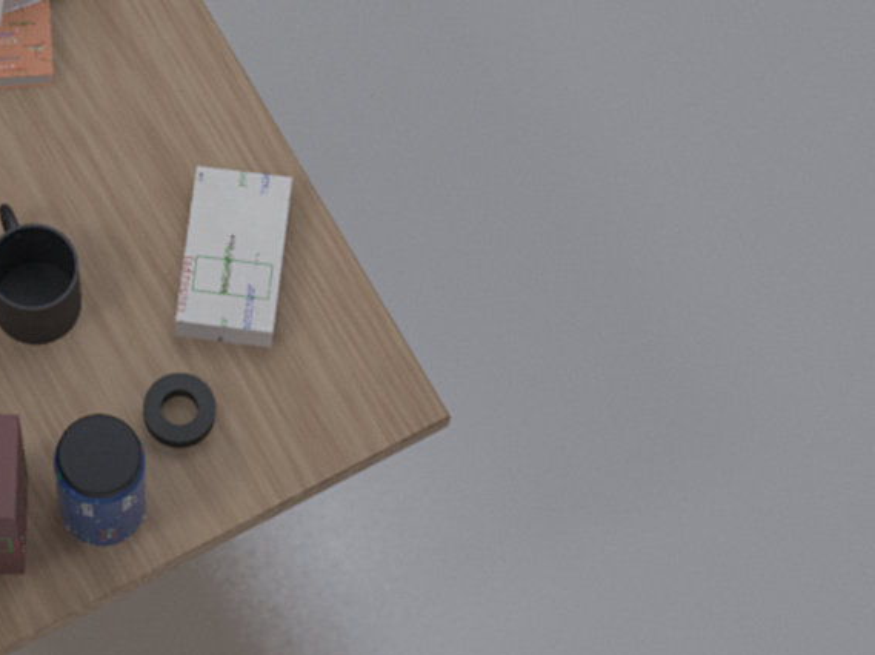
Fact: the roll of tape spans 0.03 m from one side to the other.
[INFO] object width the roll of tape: 0.03 m
